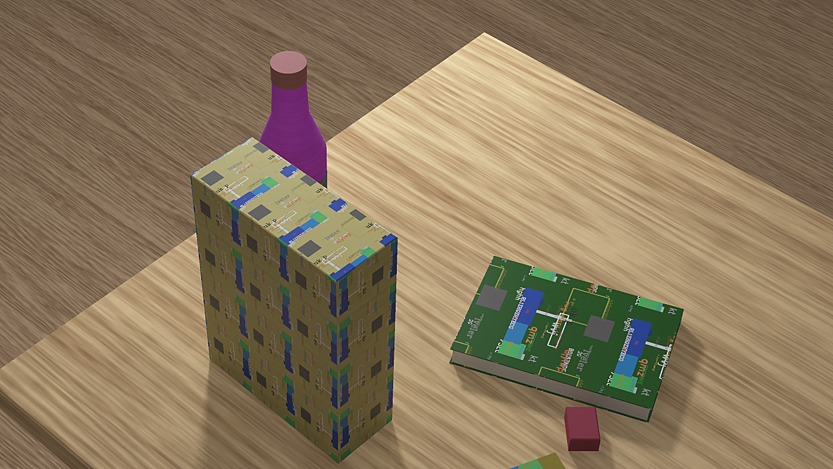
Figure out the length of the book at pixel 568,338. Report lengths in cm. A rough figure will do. 18
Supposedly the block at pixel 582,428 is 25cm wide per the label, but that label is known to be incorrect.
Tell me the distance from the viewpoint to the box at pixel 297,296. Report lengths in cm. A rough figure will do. 108
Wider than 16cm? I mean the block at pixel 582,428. Nope
